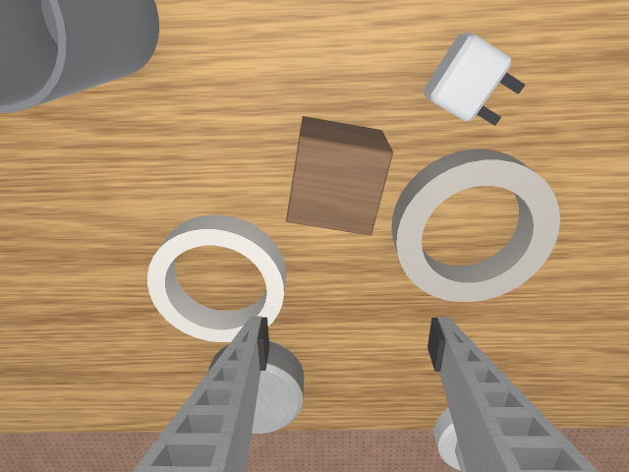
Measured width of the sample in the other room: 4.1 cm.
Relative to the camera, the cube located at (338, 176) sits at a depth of 24.7 cm.
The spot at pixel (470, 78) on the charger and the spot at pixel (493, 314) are 20 cm apart.
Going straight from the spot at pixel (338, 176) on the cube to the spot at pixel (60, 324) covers 28.5 cm.
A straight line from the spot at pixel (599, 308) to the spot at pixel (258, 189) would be 29.3 cm long.
